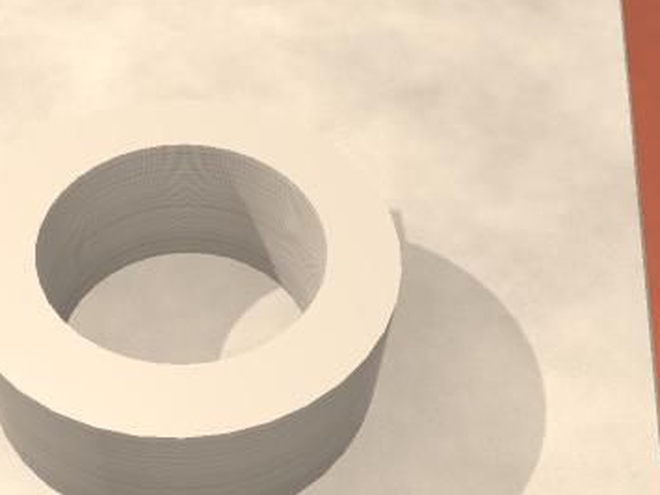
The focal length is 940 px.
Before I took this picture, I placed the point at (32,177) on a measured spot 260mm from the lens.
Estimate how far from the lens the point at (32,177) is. 260mm.
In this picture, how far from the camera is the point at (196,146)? Around 275mm.
